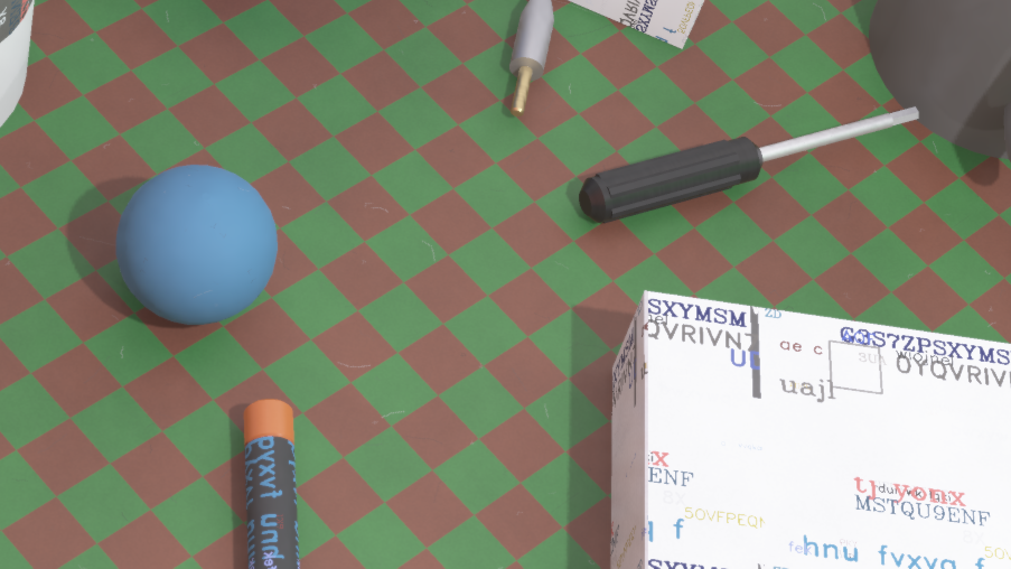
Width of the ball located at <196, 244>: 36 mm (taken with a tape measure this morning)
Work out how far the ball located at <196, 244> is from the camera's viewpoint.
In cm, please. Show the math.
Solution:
Actual size ≈ 3.6 cm (given)
Opposite edges: (130, 288), (262, 200)
Apparent size = sqrt((262 - 130)^2 + (288 - 200)^2) = 159 px
Focal length ≈ 2730 px
Distance = focal length * actual size / apparent size = 2730 * 3.6 / 159 = 61.8 cm
